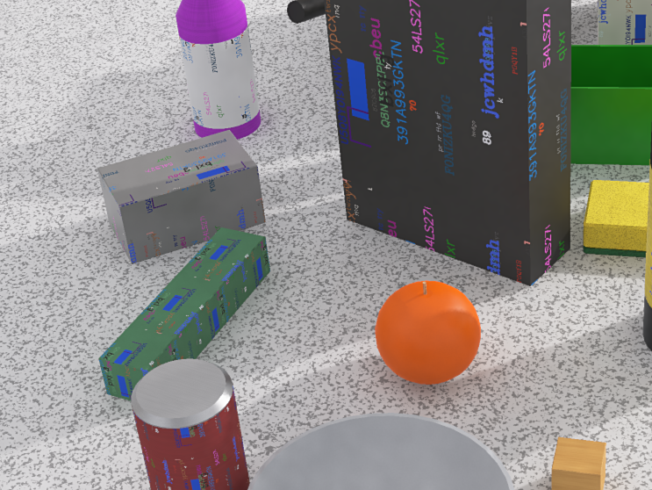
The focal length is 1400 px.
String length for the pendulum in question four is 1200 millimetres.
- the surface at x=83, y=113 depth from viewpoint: 1466 millimetres.
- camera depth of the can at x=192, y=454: 880 millimetres.
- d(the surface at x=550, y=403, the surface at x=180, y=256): 371 millimetres.
